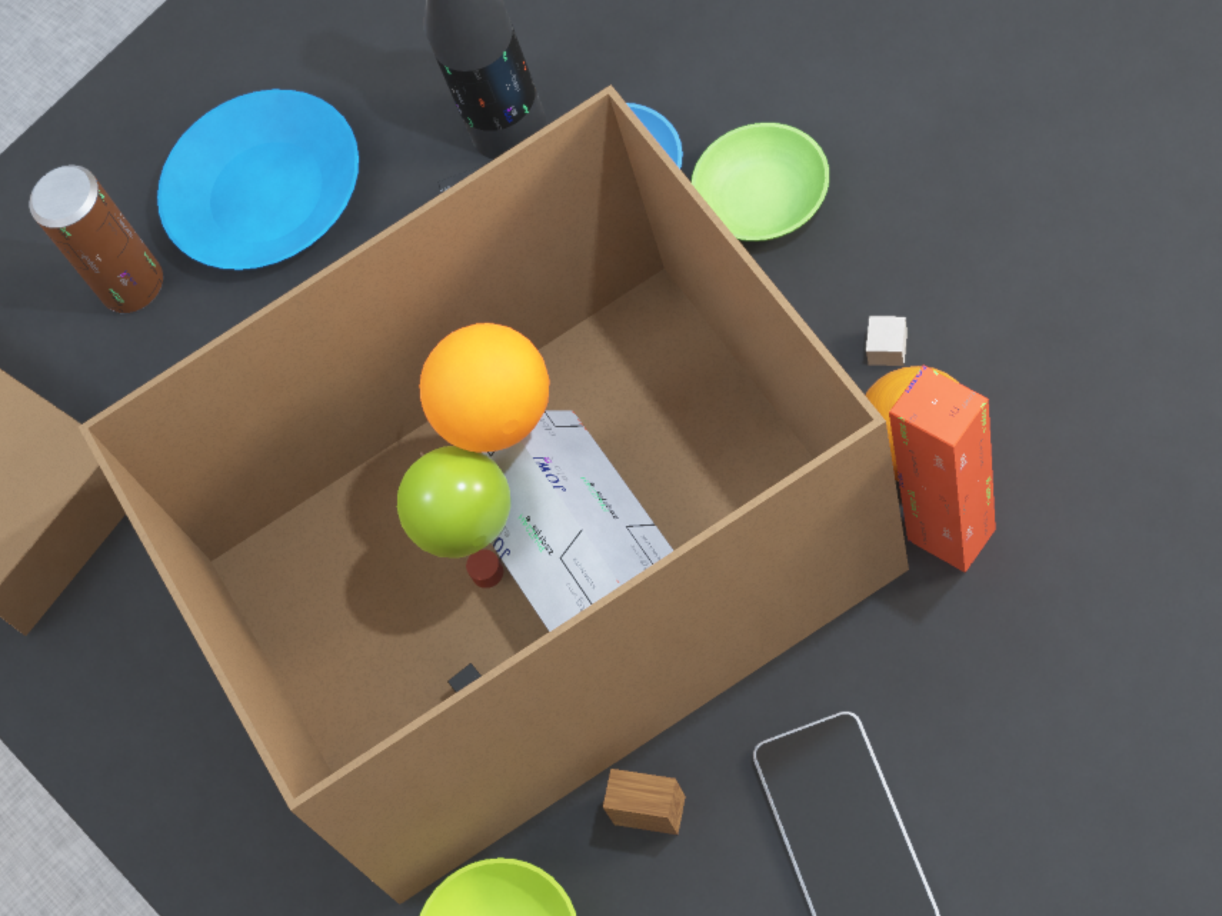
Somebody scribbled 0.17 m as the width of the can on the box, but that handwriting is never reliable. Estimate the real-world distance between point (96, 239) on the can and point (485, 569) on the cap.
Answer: Approximately 0.38 m
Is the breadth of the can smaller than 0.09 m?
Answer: Yep
